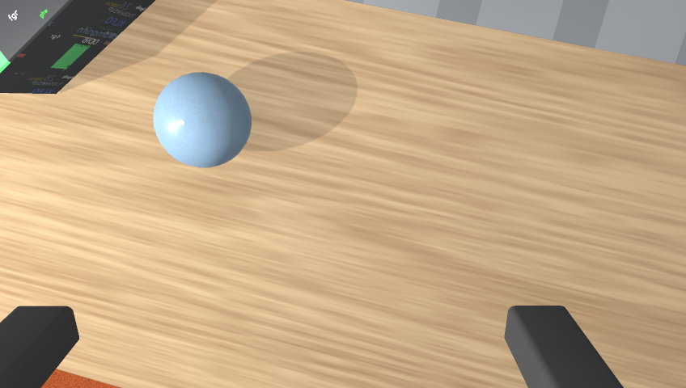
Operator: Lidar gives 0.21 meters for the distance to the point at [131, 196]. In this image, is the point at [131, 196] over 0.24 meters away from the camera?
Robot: no
